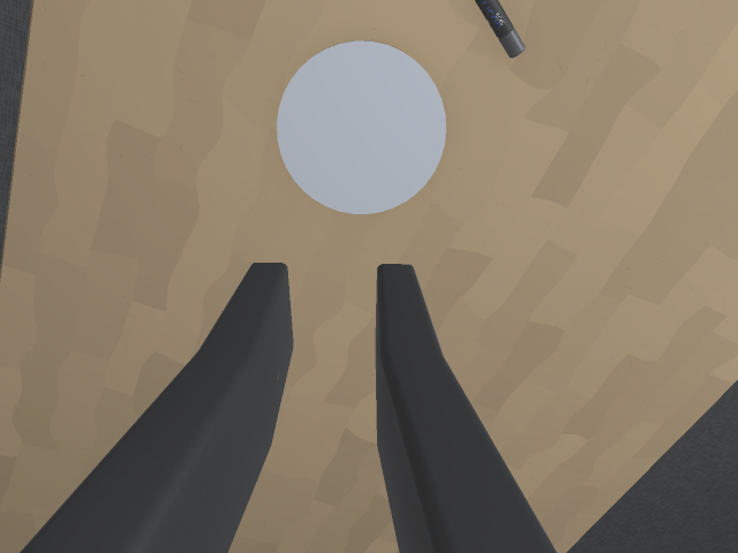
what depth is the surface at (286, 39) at 270 mm
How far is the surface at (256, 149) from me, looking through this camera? 297 mm
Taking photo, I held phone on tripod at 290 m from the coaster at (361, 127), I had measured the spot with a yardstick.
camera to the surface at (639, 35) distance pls 275 mm
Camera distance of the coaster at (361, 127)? About 289 mm, going by the photo. Is 290 m a typo?
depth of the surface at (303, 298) 347 mm
